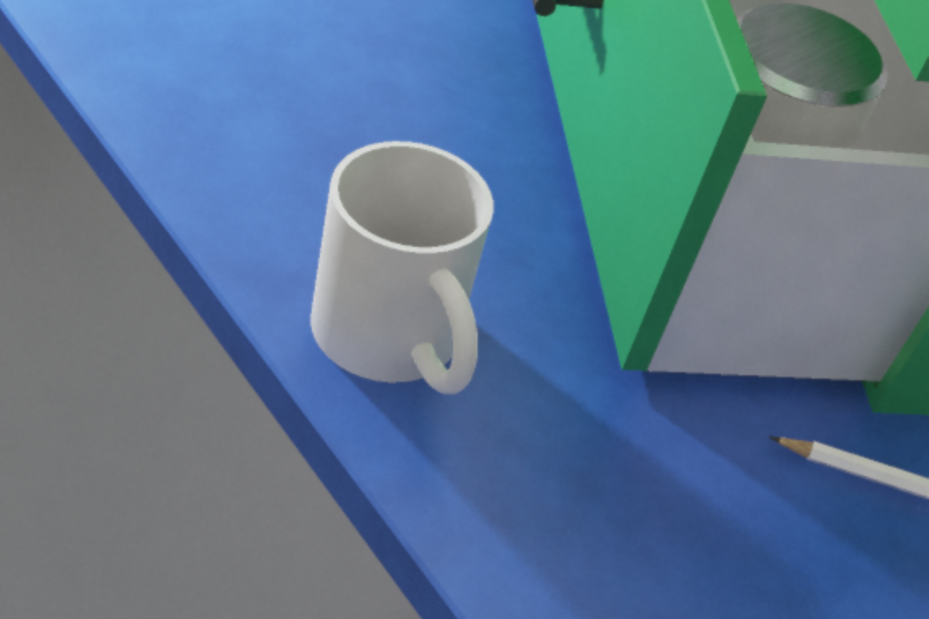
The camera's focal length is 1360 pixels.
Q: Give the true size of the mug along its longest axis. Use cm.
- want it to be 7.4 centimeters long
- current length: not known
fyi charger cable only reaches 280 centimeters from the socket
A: Approximately 10.3 centimeters.
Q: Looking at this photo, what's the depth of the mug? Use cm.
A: It's 55.5 centimeters away.
